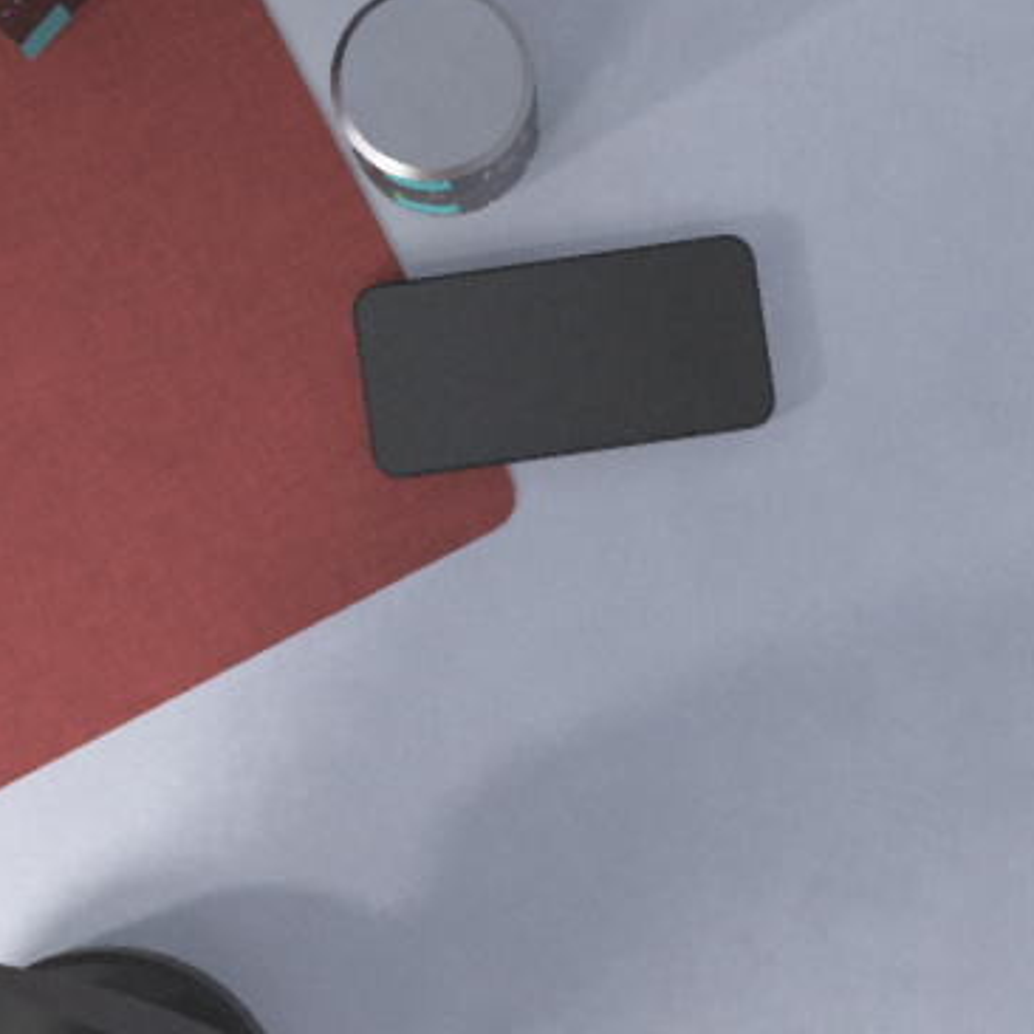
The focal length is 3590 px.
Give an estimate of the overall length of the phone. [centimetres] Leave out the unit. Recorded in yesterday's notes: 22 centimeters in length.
22
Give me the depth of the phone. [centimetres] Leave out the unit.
194
